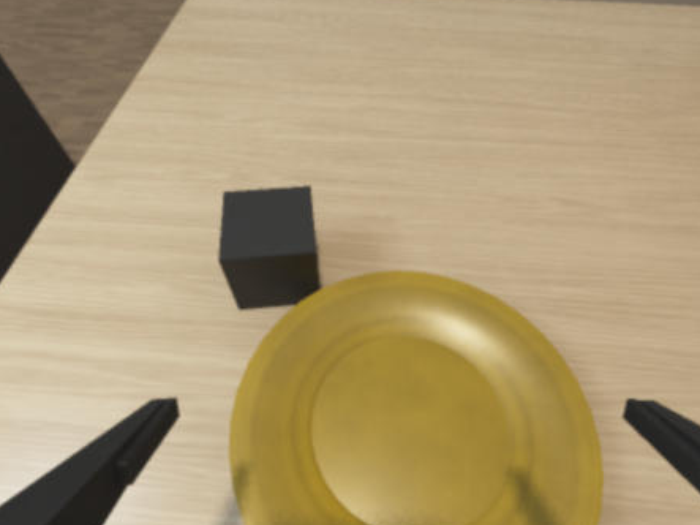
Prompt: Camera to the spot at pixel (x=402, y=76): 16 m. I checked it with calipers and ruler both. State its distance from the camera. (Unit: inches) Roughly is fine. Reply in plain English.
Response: I think there's been a mix-up: it looks like 16 inches, not 16 m.

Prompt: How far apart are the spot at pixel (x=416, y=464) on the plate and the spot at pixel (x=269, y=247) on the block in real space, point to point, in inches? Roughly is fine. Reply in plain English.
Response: Straight line: 5 inches.

